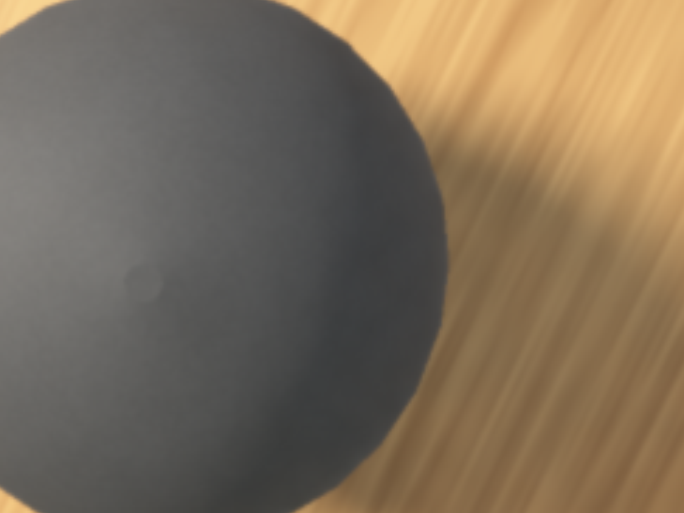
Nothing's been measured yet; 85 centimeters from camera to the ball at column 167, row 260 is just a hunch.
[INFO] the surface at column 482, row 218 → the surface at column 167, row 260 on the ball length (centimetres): 8
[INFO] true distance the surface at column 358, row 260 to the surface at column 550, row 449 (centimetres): 8
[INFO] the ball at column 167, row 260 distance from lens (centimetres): 9
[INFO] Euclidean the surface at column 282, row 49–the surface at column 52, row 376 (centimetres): 4
